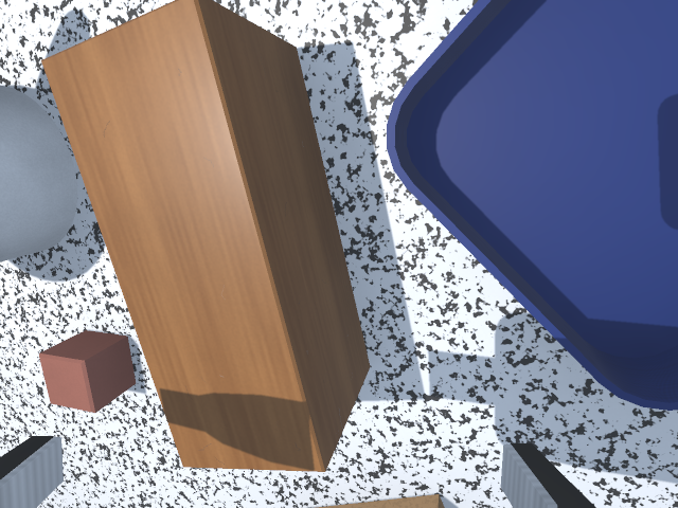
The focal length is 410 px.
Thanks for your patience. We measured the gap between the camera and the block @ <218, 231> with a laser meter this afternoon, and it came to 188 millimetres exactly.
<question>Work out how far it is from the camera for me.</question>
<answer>188 millimetres</answer>
